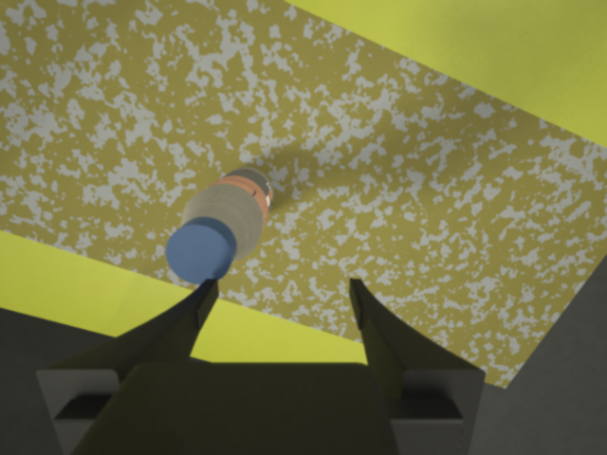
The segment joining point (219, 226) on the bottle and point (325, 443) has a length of 11.2 cm.
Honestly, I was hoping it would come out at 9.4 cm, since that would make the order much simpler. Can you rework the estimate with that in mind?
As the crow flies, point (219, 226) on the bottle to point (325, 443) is 11.2 cm.
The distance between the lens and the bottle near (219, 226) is 14 cm.
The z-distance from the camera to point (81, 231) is 27.8 cm.
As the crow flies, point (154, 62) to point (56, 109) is 9.2 cm.
